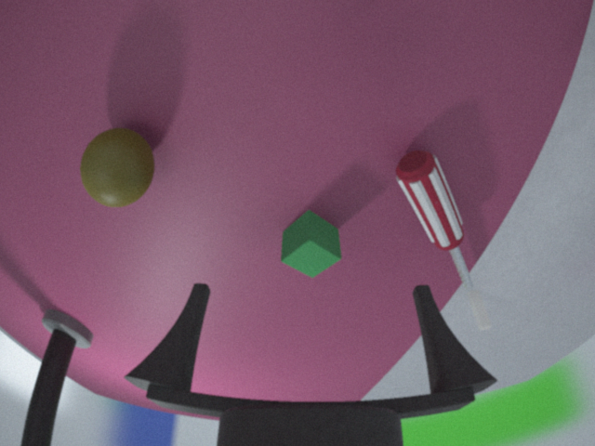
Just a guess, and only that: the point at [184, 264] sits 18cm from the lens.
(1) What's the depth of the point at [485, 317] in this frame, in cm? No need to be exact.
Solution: 129
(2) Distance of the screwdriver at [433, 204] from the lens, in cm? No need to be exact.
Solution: 15
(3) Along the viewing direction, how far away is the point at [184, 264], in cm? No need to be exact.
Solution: 23
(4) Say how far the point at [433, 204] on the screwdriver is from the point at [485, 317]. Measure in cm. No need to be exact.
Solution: 154
